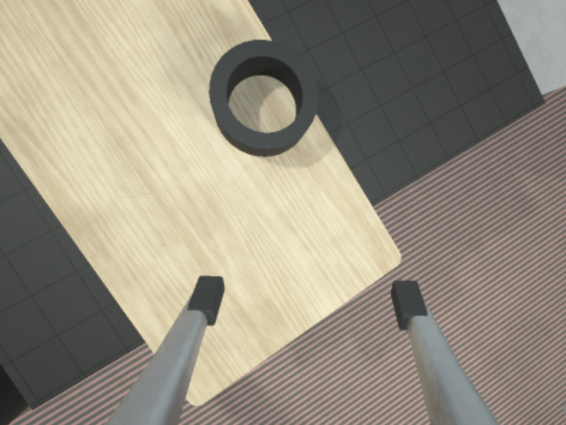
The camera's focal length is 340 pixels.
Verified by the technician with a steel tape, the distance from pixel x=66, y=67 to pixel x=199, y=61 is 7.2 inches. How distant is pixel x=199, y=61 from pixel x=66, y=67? 7.2 inches
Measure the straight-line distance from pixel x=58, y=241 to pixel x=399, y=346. 60.8 inches
